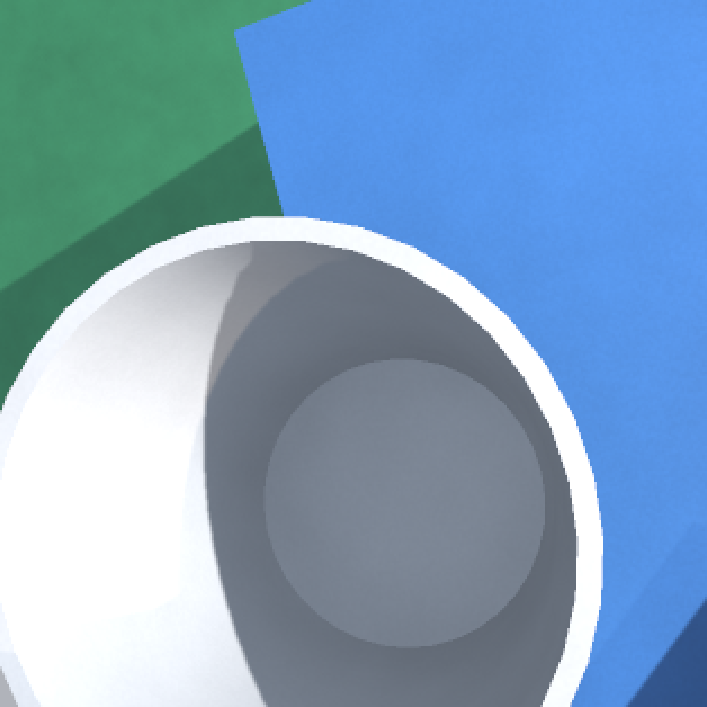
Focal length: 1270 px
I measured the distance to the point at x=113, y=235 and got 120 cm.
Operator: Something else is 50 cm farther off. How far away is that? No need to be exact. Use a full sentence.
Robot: That comes to 170 cm.
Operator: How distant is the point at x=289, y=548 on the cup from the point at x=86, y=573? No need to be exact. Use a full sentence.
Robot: In the real scene, the point at x=289, y=548 on the cup and the point at x=86, y=573 are separated by 6 cm, point to point.
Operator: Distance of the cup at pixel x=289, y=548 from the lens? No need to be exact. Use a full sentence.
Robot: In camera coordinates, the cup at pixel x=289, y=548 has a depth of 24 cm.
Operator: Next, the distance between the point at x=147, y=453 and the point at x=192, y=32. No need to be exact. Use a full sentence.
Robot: A straight line from the point at x=147, y=453 to the point at x=192, y=32 would be 104 cm long.
